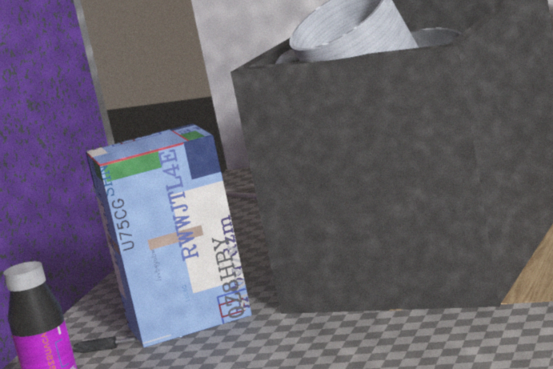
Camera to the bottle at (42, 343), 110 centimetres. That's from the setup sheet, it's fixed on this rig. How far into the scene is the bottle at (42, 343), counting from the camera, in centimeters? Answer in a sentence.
Seen from the camera, the bottle at (42, 343) lies at a depth of 110 centimetres.
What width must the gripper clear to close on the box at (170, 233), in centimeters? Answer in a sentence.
The true width of the box at (170, 233) is 11.2 centimetres.
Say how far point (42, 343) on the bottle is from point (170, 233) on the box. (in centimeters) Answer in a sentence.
Point (42, 343) on the bottle and point (170, 233) on the box are 17.3 centimetres apart.
